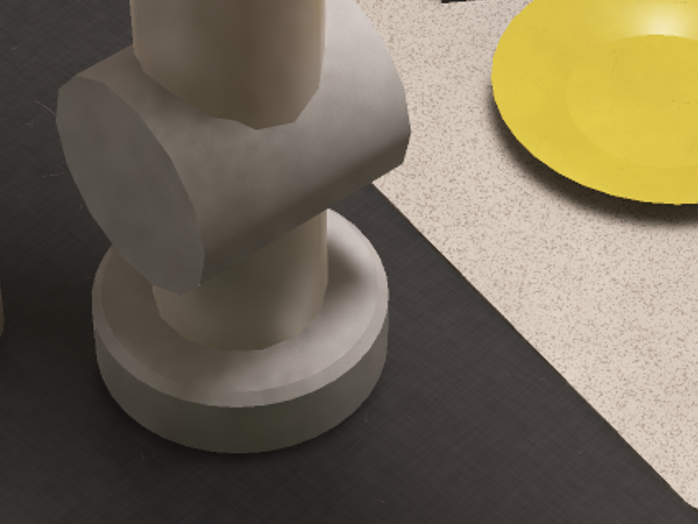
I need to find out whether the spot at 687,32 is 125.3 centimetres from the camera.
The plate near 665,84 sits 114.5 centimetres from the camera.
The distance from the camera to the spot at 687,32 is 116.5 centimetres.
